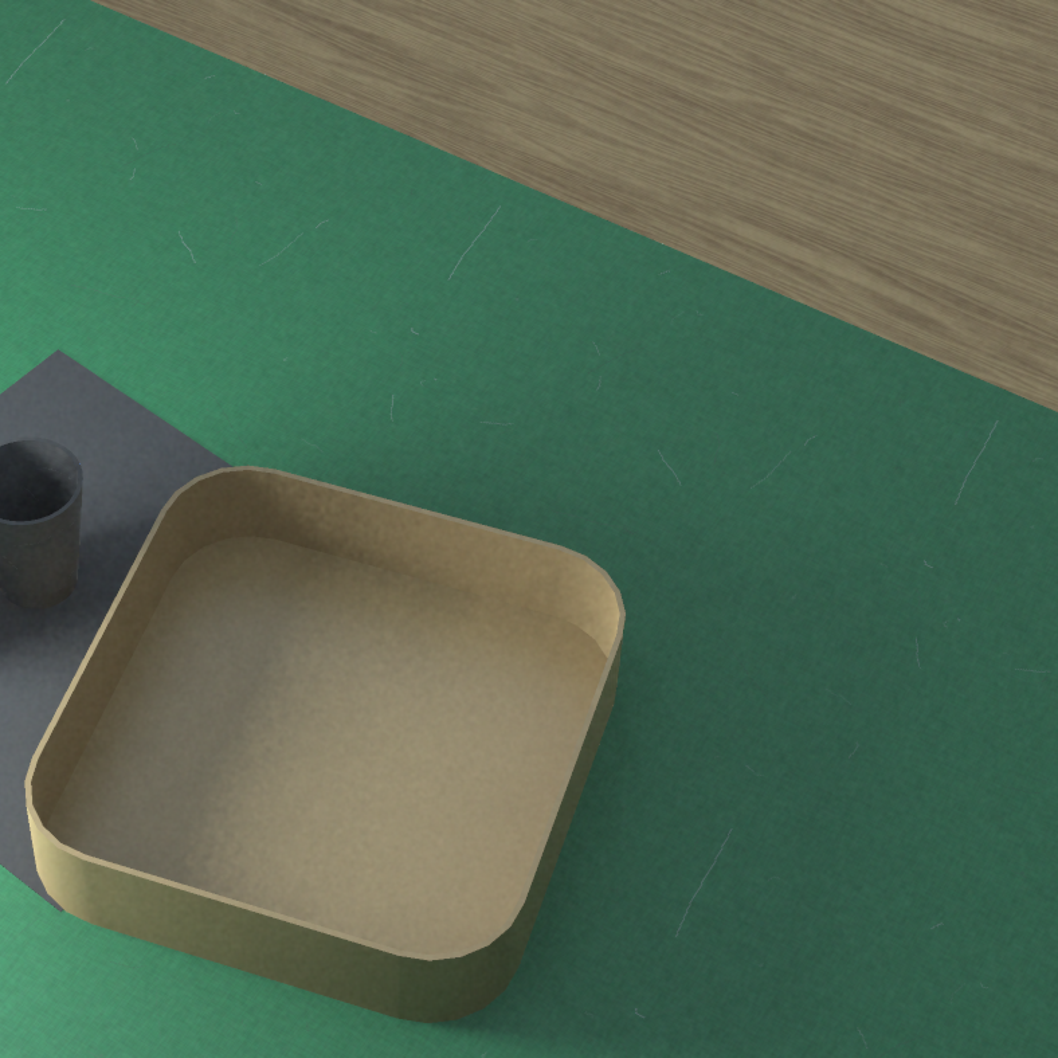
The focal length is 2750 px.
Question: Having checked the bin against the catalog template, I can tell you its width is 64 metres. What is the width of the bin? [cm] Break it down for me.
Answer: 64 metres can't be right, so I'll go by the picture.
Distance from the camera ≈ 165.9 cm
Edges: (83, 659), (573, 811)
Size in pixels = √((573 - 83)² + (811 - 659)²) = 513 px
Actual size = distance from the camera · size in pixels / focal length = 165.9 · 513 / 2750 = 30.9 cm
